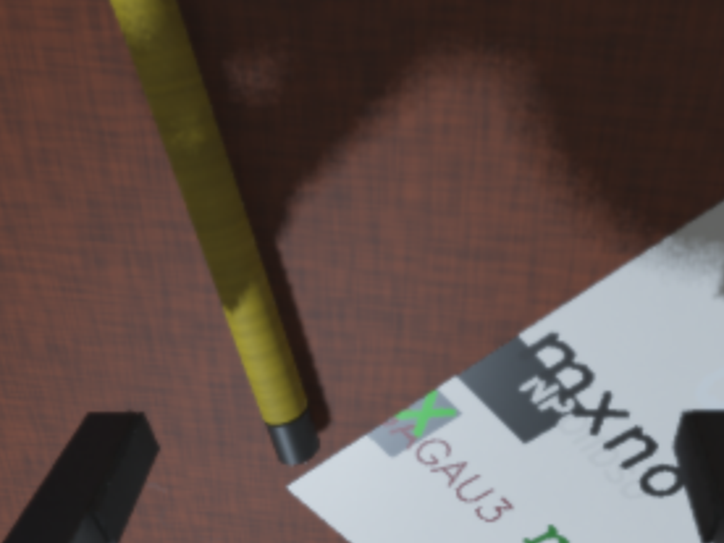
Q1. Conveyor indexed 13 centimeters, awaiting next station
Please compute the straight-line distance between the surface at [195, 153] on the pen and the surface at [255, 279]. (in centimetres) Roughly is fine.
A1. approx. 3 centimeters

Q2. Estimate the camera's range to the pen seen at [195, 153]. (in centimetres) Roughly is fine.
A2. approx. 12 centimeters

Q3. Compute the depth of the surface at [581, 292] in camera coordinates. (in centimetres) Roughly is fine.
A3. approx. 13 centimeters

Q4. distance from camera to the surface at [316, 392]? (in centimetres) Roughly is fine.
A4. approx. 16 centimeters

